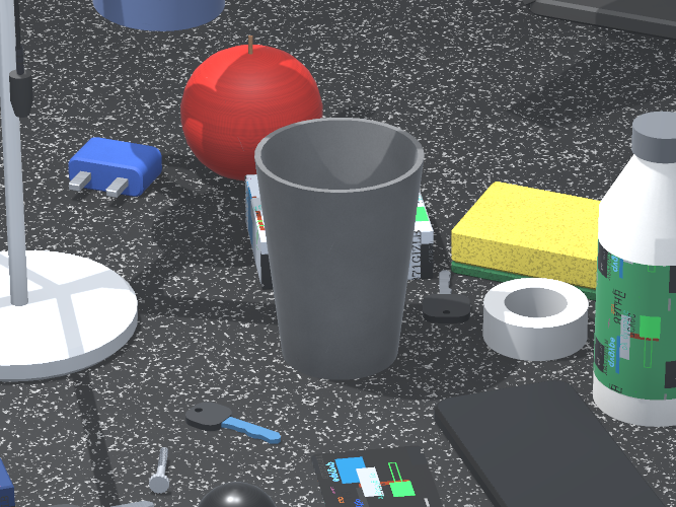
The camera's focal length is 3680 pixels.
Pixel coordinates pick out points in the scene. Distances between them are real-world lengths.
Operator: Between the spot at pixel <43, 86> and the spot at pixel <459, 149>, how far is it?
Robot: approx. 0.25 meters
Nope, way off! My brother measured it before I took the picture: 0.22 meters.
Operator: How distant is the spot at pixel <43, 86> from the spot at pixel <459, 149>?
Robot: 0.22 meters
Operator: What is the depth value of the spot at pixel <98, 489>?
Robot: approx. 1.51 meters
